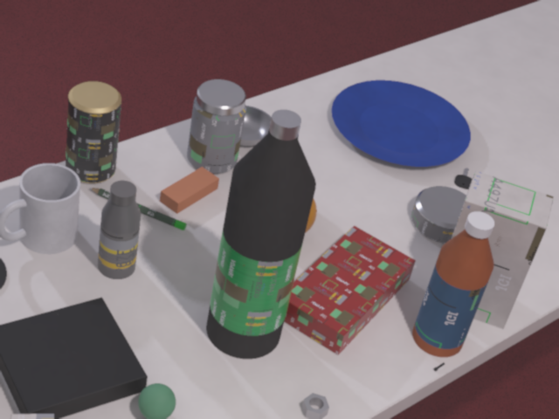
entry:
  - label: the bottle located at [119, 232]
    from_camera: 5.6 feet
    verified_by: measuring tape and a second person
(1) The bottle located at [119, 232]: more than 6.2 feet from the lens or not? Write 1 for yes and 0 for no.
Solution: 0
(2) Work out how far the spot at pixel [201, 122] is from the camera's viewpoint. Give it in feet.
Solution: Approximately 6.4 feet.
